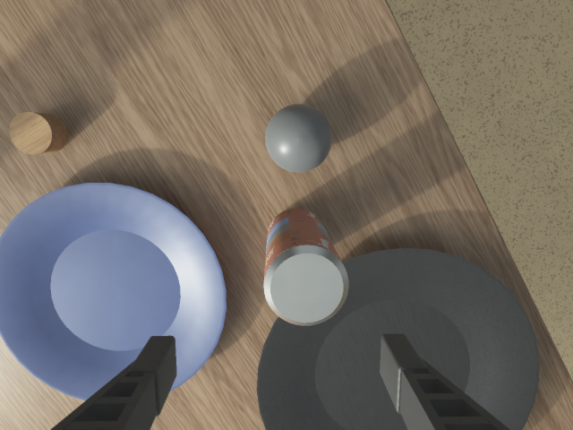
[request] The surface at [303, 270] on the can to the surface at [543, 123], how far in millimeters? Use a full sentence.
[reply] Going straight from the surface at [303, 270] on the can to the surface at [543, 123] covers 1315mm.
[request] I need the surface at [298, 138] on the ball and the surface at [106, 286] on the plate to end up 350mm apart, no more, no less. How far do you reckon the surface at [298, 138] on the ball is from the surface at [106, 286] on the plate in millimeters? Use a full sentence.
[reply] The straight-line distance between the surface at [298, 138] on the ball and the surface at [106, 286] on the plate is 229mm.
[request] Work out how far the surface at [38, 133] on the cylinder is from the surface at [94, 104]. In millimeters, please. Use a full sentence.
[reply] The distance from the surface at [38, 133] on the cylinder to the surface at [94, 104] is 51mm.
